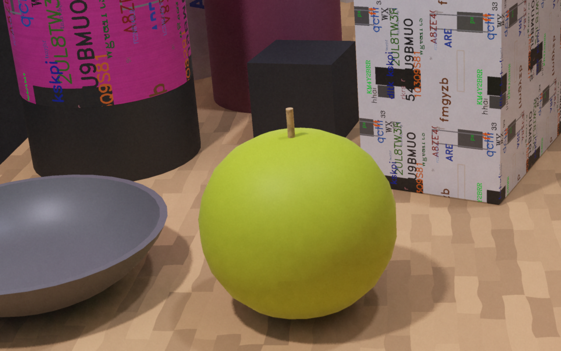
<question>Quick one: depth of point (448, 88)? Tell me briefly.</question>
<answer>Point (448, 88) sits about 16.6 in away.</answer>
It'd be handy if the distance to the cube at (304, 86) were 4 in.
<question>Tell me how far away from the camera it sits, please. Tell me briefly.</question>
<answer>The cube at (304, 86) sits about 19.7 in away.</answer>
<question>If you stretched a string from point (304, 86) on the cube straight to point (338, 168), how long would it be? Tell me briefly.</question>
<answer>Roughly 7 in.</answer>
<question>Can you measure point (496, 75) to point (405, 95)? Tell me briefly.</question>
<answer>They're about 1.7 in apart.</answer>
